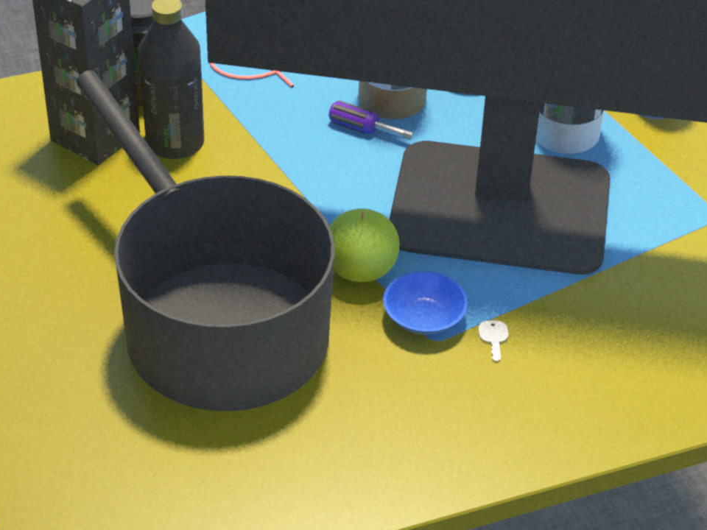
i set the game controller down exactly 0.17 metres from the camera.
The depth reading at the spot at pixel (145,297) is 1.64 metres.
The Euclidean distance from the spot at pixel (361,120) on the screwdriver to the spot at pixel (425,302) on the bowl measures 0.27 metres.
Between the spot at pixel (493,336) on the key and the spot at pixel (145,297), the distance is 0.34 metres.
